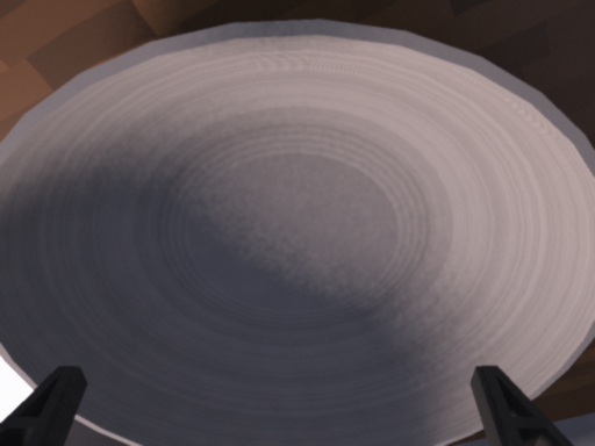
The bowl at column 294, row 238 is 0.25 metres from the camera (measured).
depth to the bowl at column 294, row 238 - 0.25 metres.
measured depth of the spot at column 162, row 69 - 0.152 metres.
